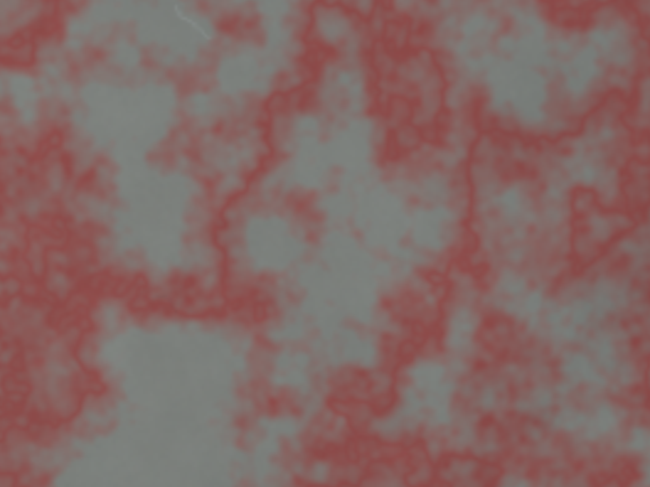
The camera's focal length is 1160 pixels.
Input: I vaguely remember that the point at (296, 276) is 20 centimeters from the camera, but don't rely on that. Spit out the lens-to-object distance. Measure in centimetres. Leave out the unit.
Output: 15.6
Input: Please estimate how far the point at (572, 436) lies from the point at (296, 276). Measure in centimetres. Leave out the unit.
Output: 4.3
